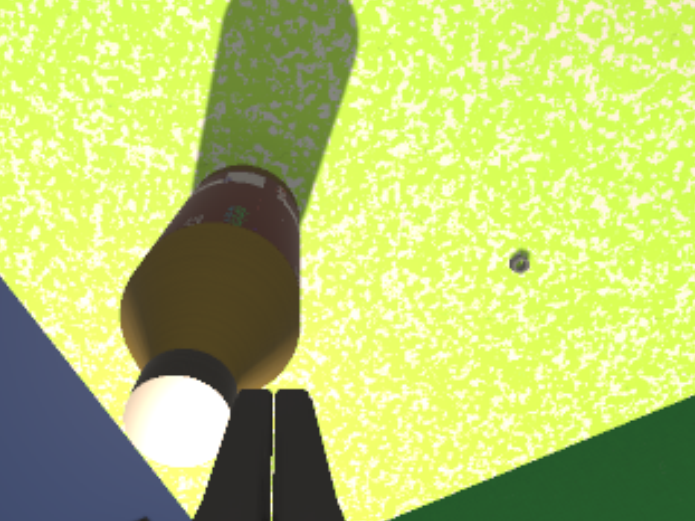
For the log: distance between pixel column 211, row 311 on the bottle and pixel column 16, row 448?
56.7 inches

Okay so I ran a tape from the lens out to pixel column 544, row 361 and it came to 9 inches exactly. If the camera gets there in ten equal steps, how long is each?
0.9 inches

